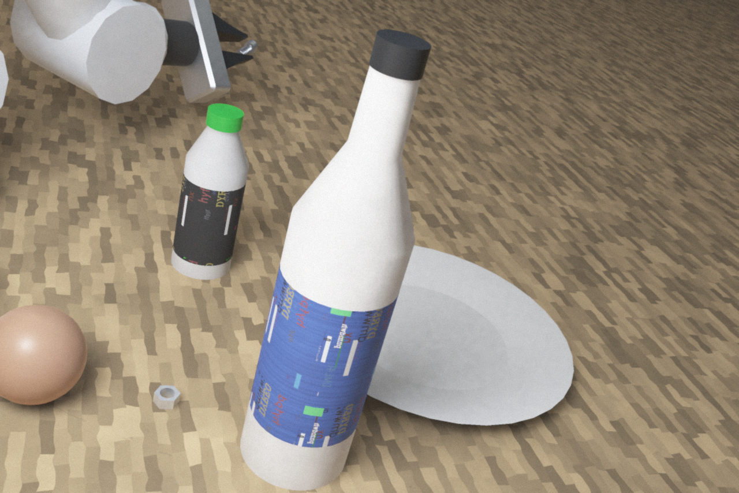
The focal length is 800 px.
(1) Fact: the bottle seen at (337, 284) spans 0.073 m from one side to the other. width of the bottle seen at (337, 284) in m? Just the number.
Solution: 0.073
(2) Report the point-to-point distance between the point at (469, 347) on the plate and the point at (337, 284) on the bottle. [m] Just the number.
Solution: 0.299
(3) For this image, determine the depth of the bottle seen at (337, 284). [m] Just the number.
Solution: 0.457
